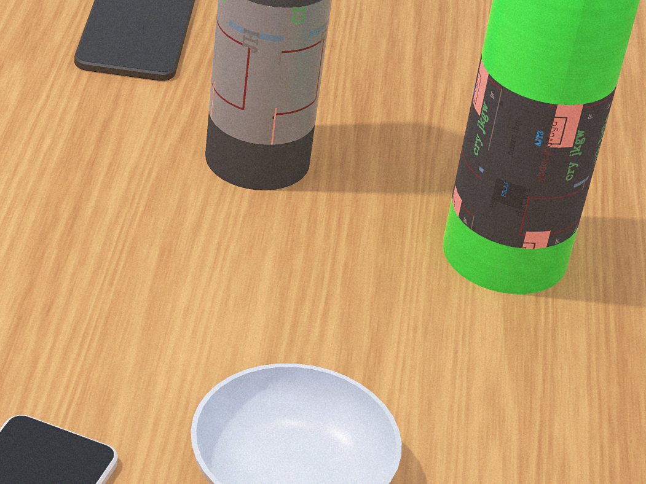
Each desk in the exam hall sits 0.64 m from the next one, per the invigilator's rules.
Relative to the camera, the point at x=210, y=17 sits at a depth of 1.315 m.
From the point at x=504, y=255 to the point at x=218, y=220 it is 0.199 m.
